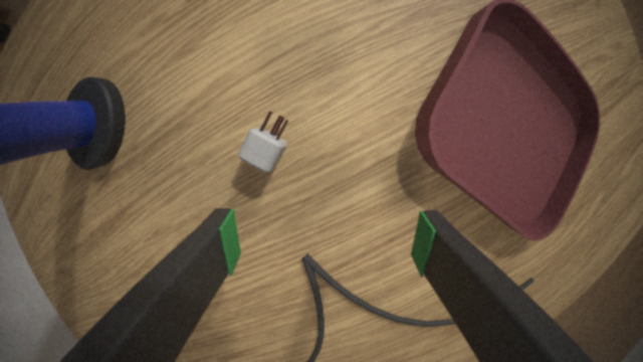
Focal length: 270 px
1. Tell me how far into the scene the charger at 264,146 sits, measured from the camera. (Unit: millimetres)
167 millimeters
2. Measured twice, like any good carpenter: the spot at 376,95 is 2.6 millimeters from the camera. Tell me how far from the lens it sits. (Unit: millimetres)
That 2.6 millimeters doesn't fit this picture. I'd estimate 189 millimeters.
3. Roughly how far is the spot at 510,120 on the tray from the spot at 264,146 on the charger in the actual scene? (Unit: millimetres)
204 millimeters
